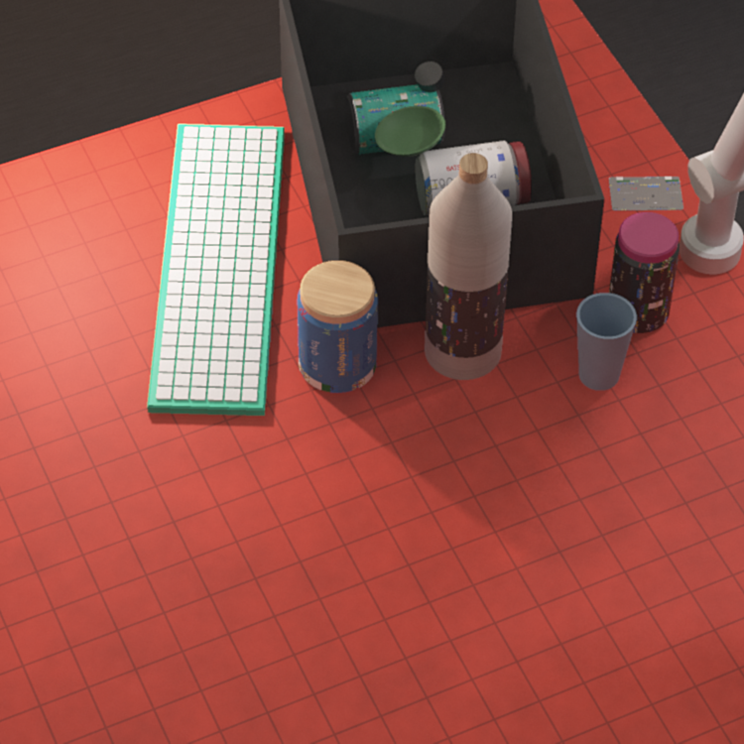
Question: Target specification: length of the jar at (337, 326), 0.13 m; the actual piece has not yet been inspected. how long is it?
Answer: Approximately 0.15 m.

